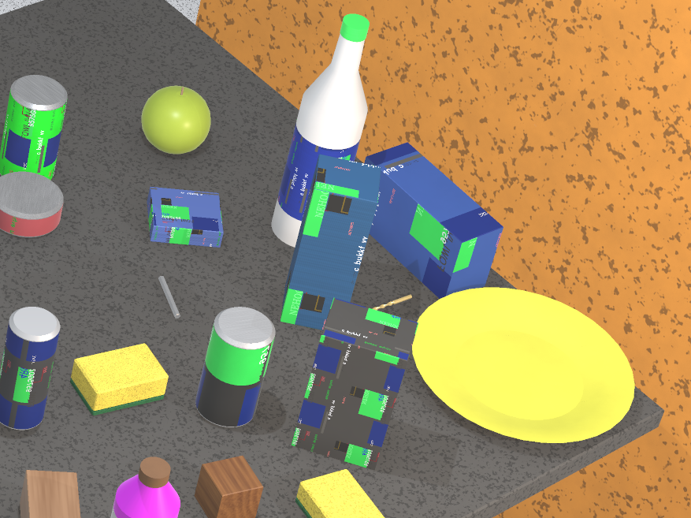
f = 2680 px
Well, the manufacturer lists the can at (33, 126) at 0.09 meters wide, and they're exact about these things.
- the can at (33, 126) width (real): 0.09 meters
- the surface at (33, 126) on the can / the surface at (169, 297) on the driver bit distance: 0.35 meters
